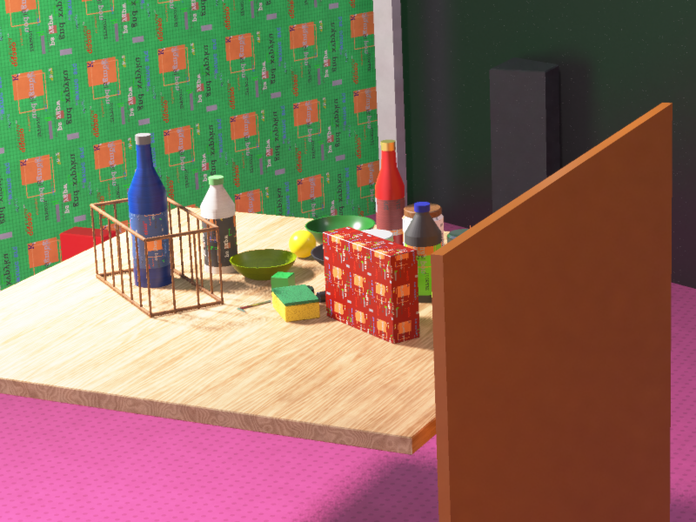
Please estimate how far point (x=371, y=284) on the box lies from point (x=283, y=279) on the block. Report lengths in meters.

about 0.32 meters

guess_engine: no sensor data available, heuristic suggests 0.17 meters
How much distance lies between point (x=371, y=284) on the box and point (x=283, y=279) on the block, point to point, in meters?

about 0.32 meters

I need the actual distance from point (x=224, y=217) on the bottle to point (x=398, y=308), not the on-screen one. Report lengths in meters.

about 0.58 meters

